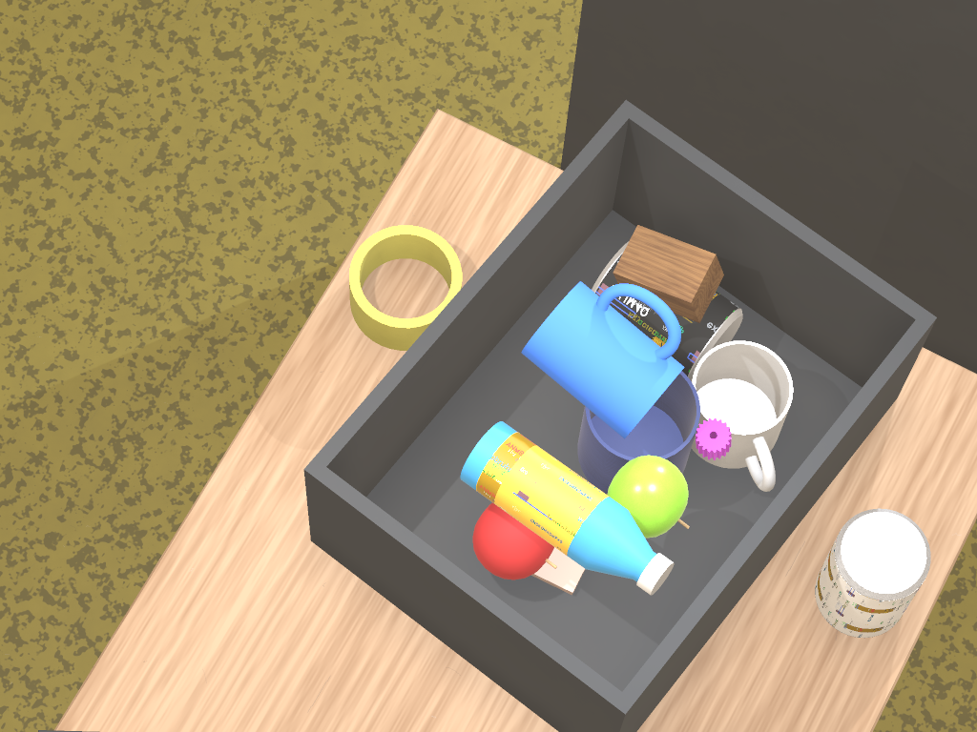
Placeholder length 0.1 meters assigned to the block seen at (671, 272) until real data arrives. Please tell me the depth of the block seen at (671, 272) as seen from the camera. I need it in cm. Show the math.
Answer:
Real size ≈ 7.9 cm
Opposite edges: (625, 248), (713, 293)
Size in the image = sqrt((713 - 625)^2 + (293 - 248)^2) = 99 px
Focal length ≈ 2580 px
Depth = focal length * real size / size in the image = 2580 * 7.9 / 99 = 205.9 cm
